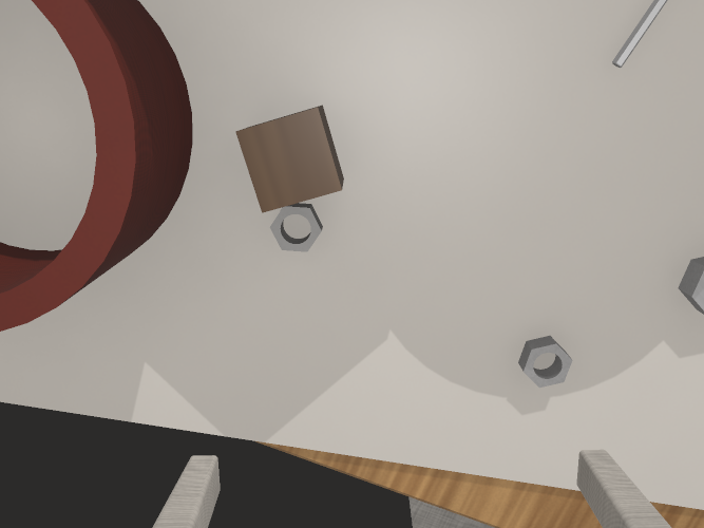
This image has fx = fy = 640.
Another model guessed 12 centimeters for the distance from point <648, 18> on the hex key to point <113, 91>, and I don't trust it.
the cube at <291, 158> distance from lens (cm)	16.1
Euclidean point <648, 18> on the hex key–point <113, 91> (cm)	13.6
